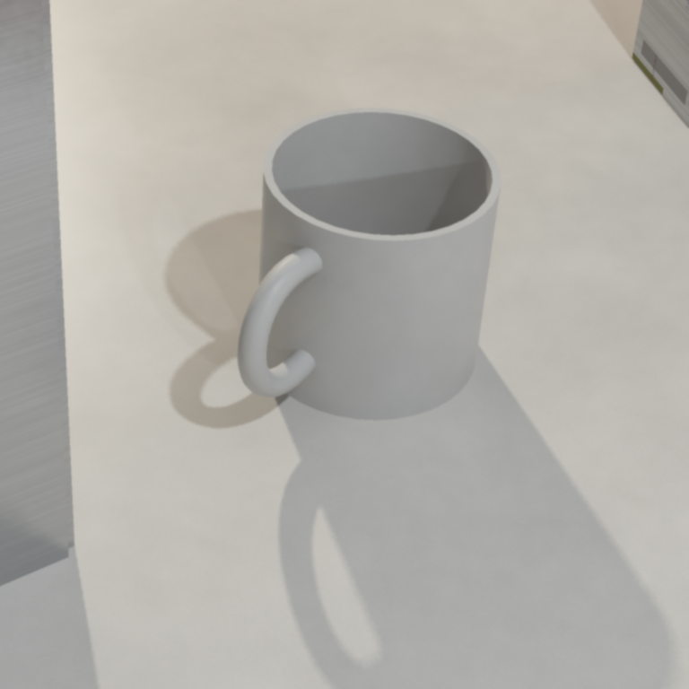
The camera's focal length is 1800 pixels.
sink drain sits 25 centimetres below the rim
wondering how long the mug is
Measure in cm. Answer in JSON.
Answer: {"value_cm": 11.5}
